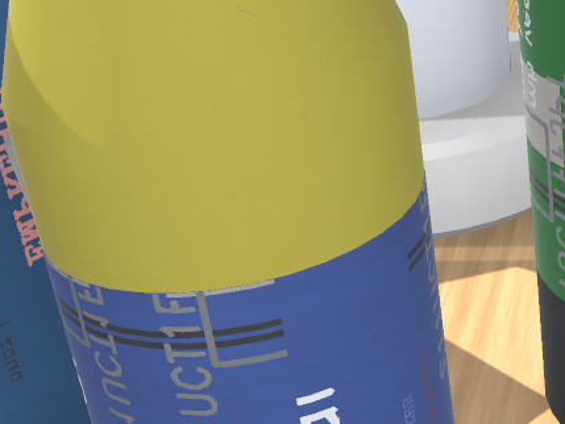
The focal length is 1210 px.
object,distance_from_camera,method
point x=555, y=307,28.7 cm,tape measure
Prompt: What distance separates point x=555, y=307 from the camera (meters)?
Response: 0.287 meters.

